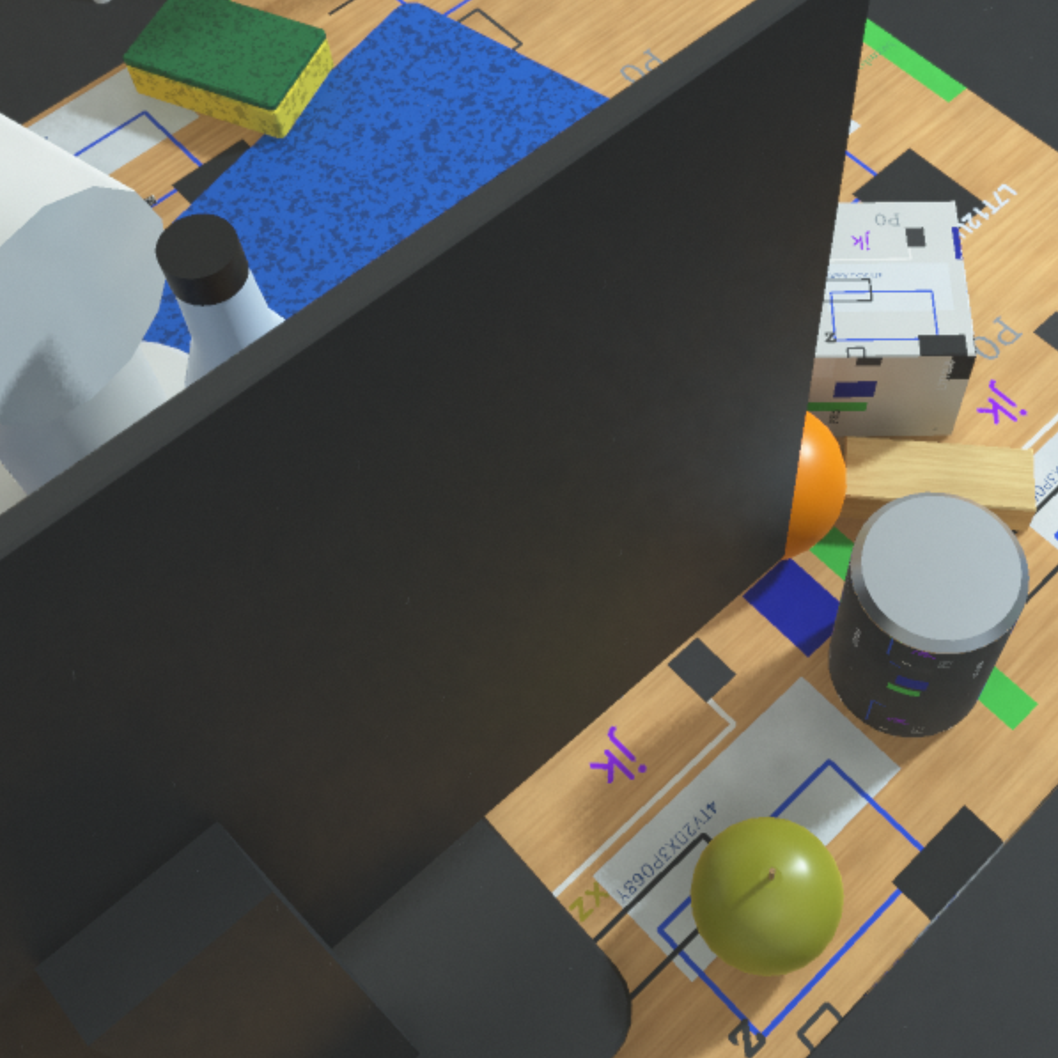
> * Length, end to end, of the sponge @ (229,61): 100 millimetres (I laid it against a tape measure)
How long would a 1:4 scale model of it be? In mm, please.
That would be 25 millimetres.
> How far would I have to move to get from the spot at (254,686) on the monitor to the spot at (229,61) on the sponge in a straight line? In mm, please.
Straight line: 559 millimetres.
